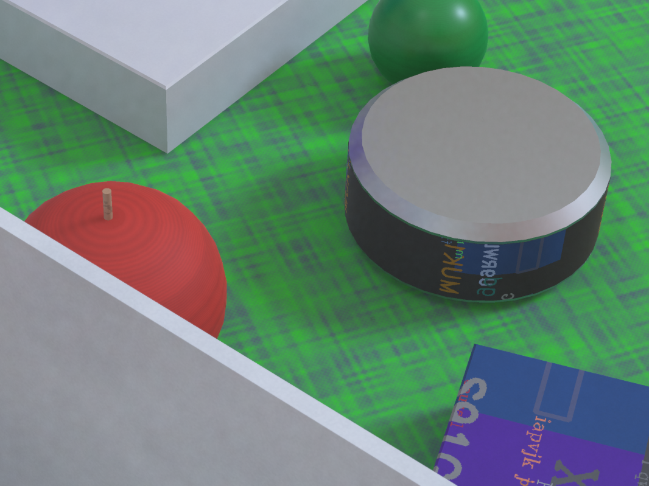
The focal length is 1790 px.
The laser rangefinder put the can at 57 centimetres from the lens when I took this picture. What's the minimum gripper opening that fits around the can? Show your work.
Distance = 57.0 cm (given)
Opposite edges: (346, 166), (604, 202)
Apparent span = sqrt((604 - 346)^2 + (202 - 166)^2) = 260 px
Physical span = distance * apparent span / focal length = 57.0 * 260 / 1790 = 8.3 cm
